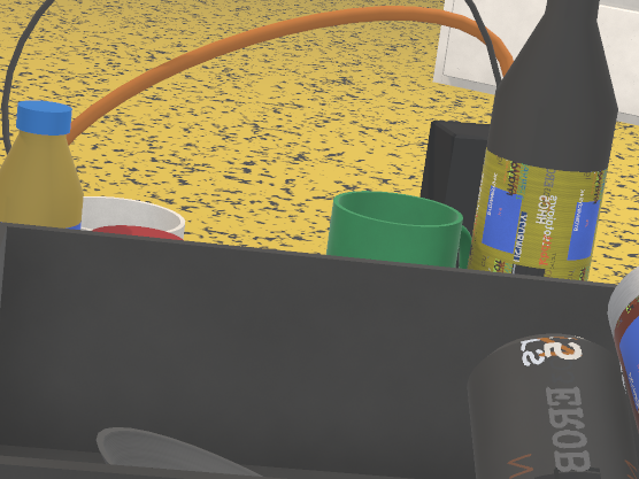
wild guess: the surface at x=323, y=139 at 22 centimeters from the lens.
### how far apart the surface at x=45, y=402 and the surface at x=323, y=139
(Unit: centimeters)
90.2 centimeters

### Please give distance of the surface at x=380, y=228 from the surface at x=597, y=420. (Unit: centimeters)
34.9 centimeters

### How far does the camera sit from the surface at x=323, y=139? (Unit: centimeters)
174.8 centimeters

